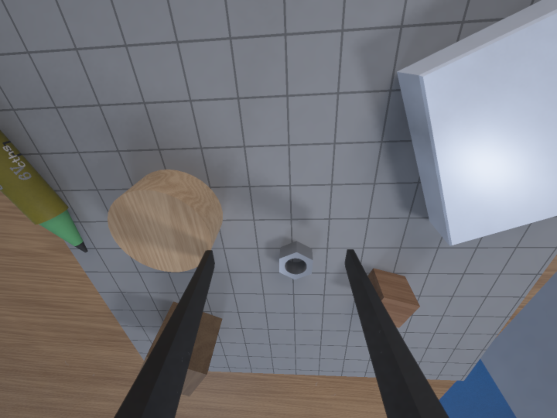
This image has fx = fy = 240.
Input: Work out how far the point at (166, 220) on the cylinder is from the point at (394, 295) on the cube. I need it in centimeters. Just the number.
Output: 12.9
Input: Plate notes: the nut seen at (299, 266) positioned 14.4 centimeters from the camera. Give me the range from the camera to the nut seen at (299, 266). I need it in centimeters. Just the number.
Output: 14.4
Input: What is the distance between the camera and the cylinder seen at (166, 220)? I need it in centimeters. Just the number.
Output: 10.9
